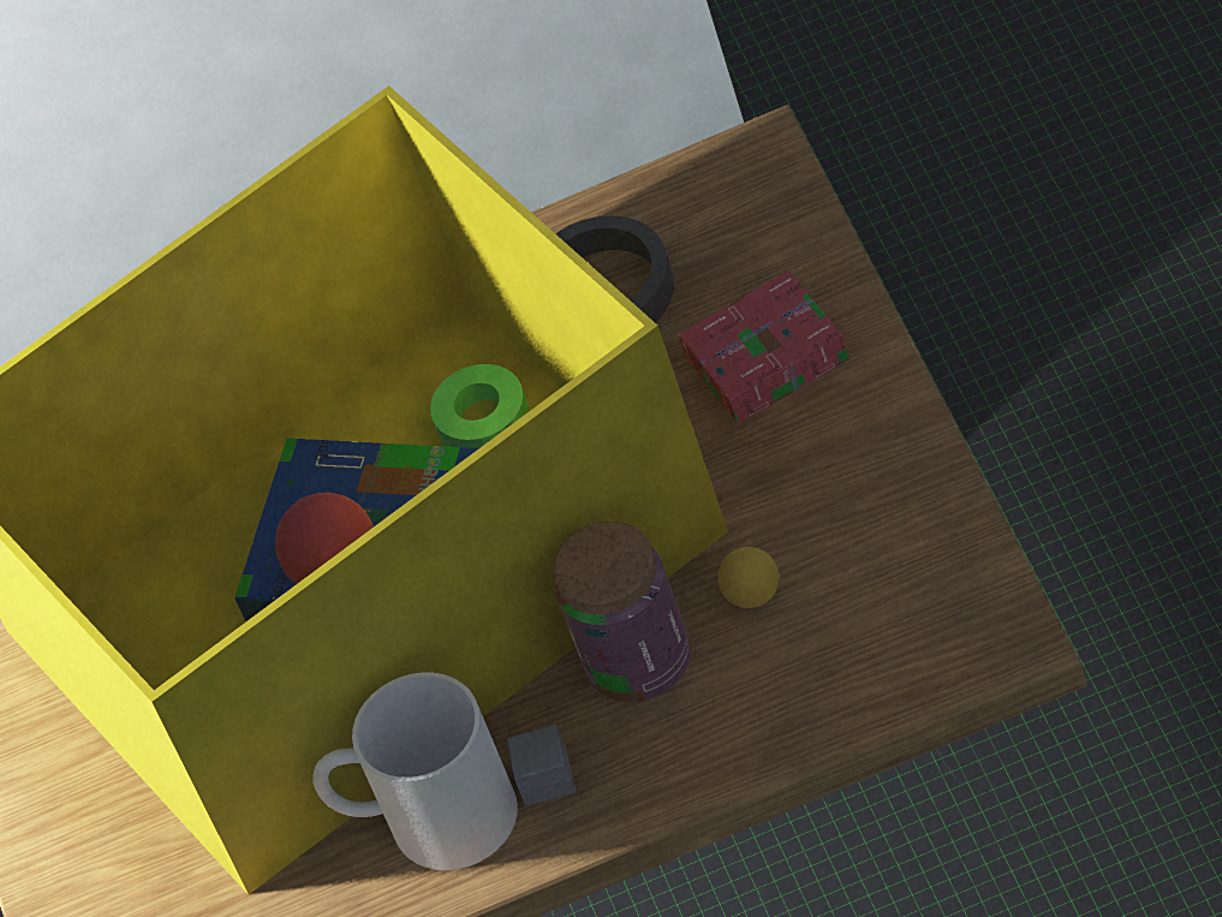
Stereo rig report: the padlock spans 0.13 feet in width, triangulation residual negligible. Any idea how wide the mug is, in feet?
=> 0.4 feet
